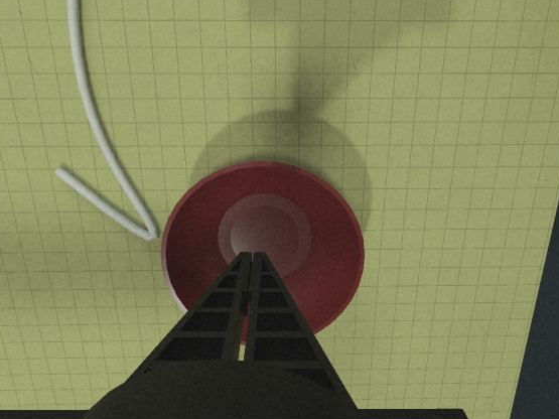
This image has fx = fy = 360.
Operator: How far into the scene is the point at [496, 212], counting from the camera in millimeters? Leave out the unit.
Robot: 259
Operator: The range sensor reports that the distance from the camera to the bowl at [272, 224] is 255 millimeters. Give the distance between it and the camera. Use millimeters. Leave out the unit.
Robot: 255
